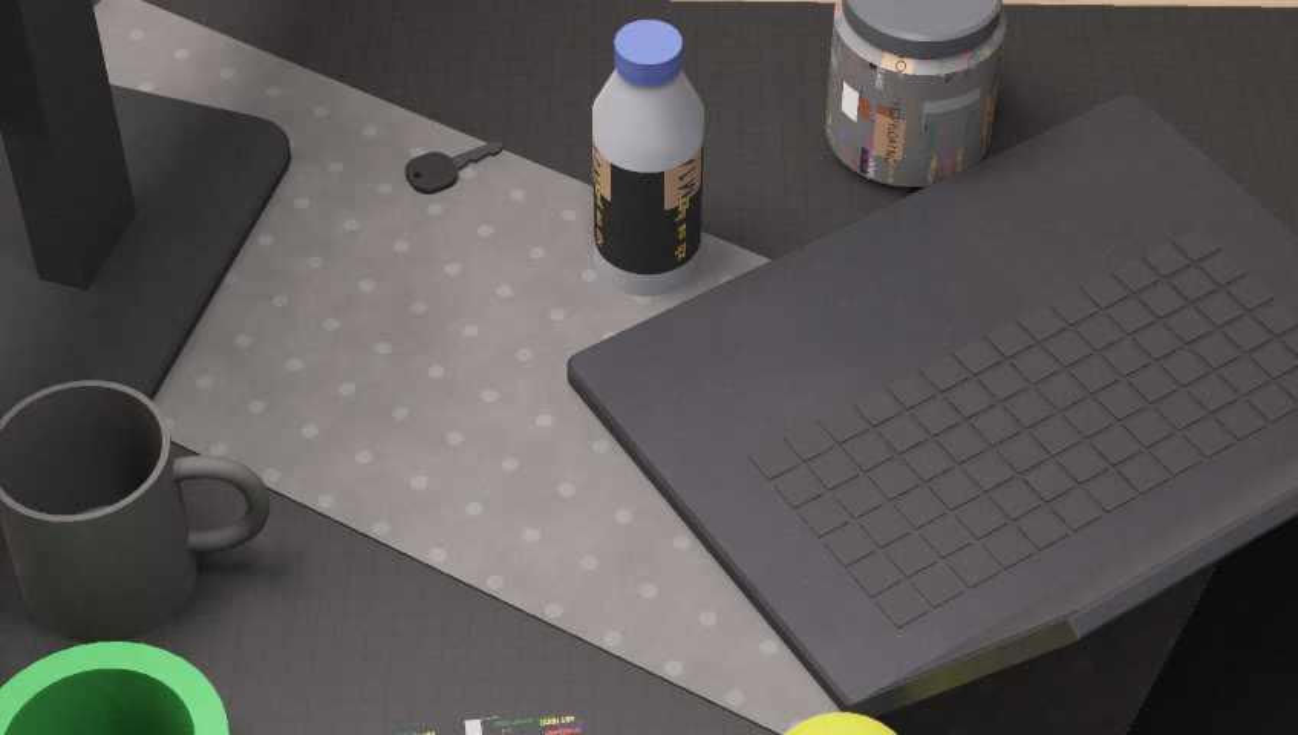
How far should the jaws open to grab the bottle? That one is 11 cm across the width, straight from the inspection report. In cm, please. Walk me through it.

Physical size ≈ 11.0 cm (given)
Answer: 11.0 cm
